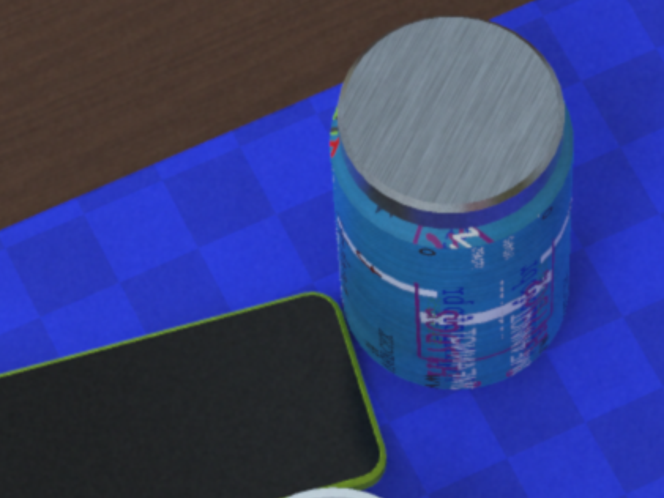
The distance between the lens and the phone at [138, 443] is 1.32 m.
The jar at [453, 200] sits 1.22 m from the camera.
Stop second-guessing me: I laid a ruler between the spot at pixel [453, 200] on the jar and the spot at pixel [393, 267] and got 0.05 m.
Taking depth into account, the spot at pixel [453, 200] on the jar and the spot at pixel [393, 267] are 0.05 m apart.
